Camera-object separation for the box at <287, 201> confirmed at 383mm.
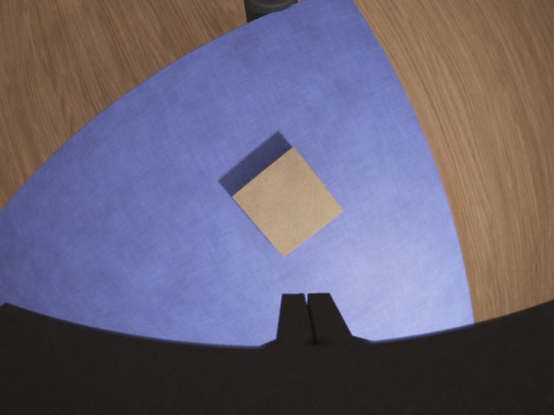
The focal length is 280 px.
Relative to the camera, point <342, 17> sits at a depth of 360mm.
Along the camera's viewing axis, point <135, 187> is 399mm out.
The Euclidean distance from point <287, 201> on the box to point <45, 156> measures 1379mm.
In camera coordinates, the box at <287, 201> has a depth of 383mm.
